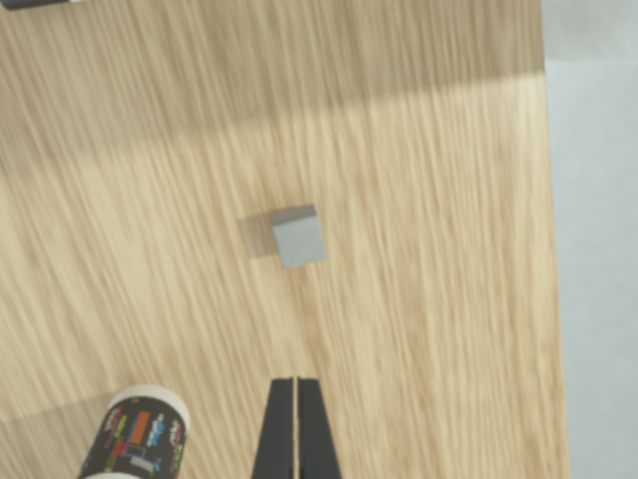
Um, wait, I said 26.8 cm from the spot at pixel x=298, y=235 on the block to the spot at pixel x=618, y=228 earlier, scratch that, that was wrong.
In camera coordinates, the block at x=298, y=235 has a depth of 34.8 cm.
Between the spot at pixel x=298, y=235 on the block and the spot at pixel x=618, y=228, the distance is 133.6 cm.
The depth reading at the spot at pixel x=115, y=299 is 38.5 cm.
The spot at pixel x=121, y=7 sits 32.1 cm from the camera.
